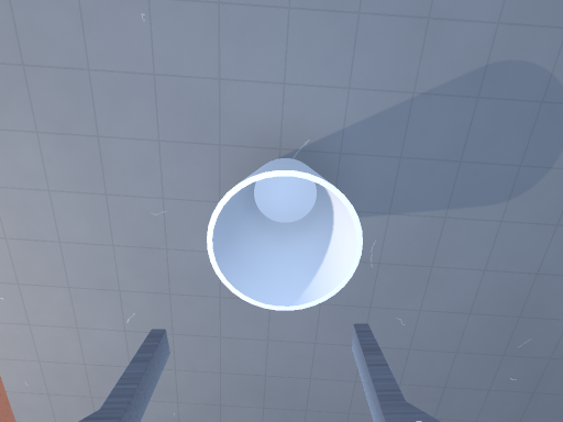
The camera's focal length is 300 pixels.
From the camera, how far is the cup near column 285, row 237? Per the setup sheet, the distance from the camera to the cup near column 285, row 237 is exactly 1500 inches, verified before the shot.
I think there's been a mix-up: it looks like 9.4 inches, not 1500 inches.
